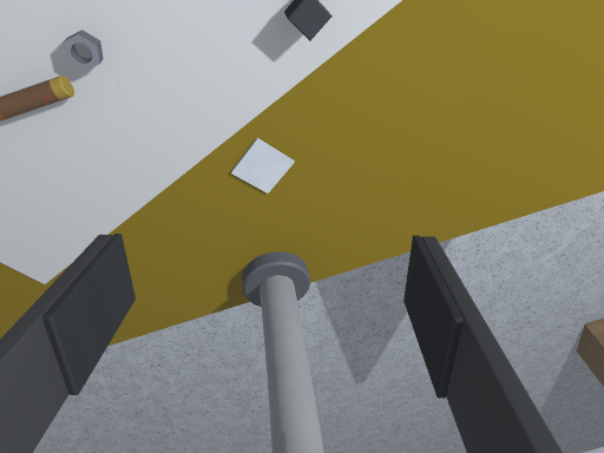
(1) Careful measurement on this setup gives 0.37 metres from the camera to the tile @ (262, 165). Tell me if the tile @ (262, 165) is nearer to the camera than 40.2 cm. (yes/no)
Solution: yes
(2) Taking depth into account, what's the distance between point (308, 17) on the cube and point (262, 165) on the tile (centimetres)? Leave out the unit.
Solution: 13.2
